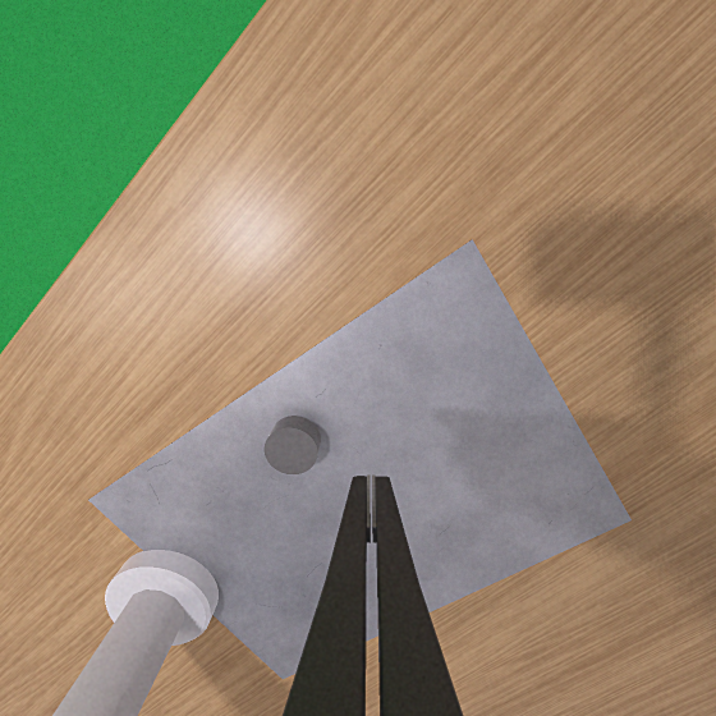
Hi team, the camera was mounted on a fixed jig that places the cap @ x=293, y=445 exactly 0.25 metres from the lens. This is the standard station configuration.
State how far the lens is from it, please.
0.25 metres
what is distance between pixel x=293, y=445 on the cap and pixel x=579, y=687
0.384 metres
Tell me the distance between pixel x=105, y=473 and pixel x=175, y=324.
0.146 metres
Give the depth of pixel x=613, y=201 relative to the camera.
0.214 metres
